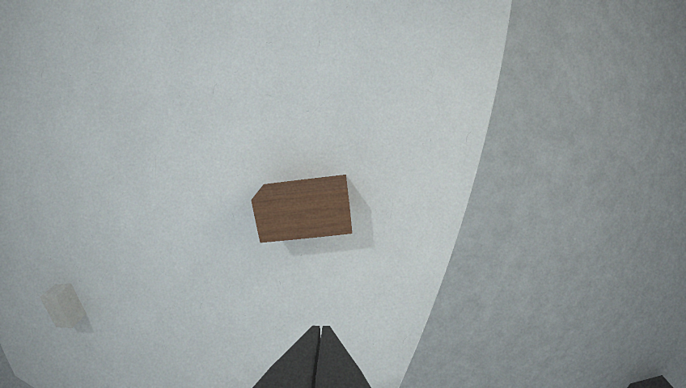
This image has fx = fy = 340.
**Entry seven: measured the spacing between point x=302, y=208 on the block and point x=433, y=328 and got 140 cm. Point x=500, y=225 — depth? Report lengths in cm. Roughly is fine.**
Around 131 cm.

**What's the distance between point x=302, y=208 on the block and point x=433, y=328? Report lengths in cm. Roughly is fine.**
140 cm.

